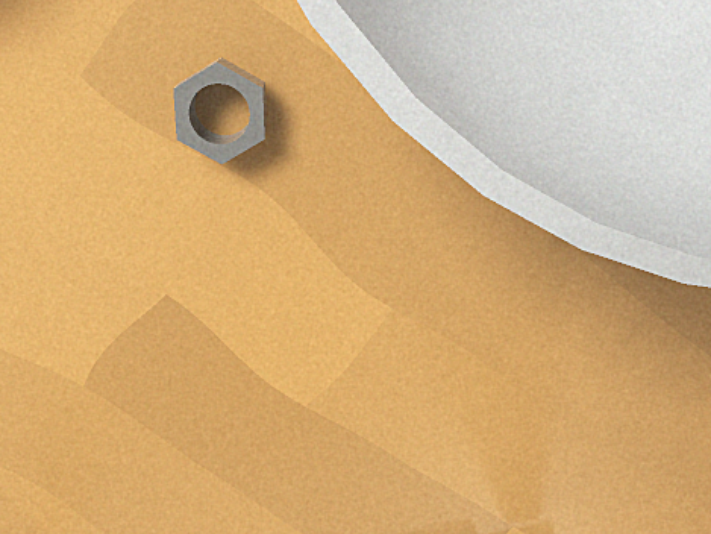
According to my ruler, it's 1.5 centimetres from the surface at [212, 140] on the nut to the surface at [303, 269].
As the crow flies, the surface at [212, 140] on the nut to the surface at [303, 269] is 1.5 centimetres.
